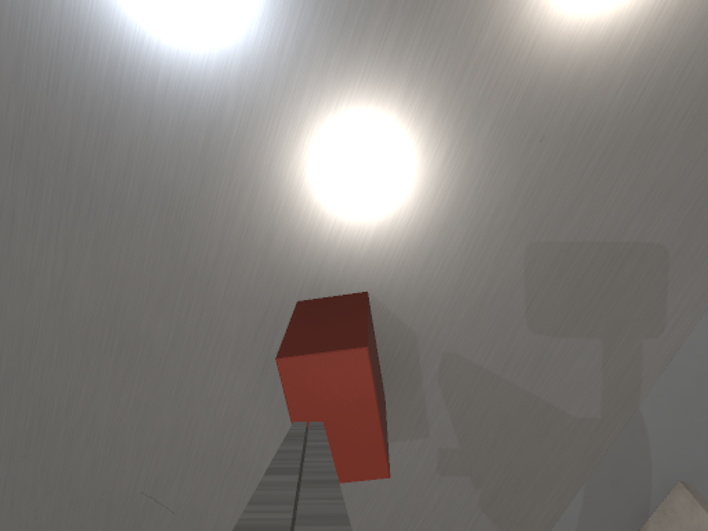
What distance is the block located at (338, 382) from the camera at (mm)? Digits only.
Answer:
165
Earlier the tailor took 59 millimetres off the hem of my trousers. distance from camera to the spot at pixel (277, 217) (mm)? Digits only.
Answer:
202
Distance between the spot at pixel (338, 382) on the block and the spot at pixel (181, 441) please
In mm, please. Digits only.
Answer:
130
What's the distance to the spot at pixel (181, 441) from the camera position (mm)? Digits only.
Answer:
244
